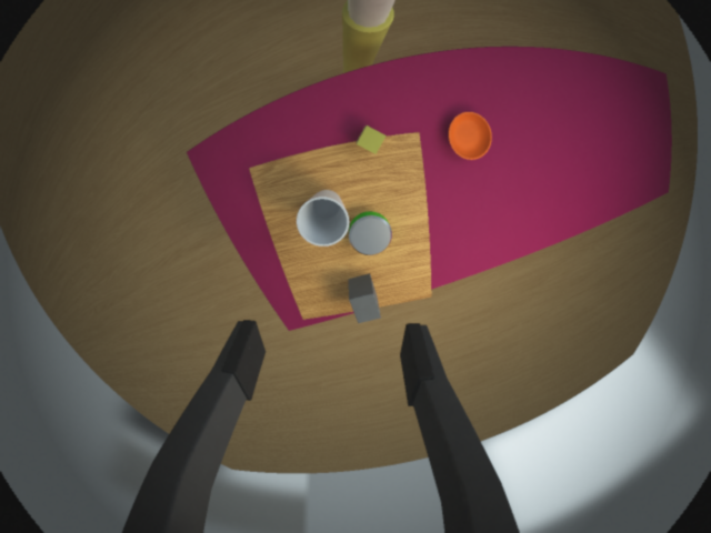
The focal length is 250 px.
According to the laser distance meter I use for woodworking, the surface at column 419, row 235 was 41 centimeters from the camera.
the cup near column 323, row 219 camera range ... 38 centimeters
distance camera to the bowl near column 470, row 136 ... 32 centimeters
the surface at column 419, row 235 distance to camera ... 41 centimeters
